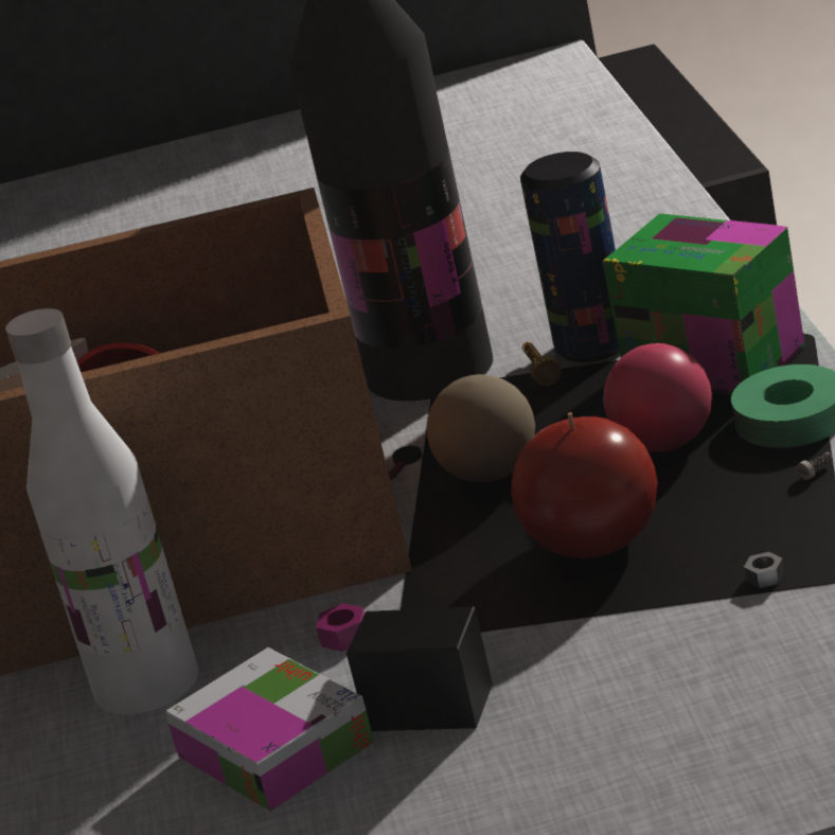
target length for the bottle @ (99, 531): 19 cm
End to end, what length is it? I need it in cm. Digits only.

24

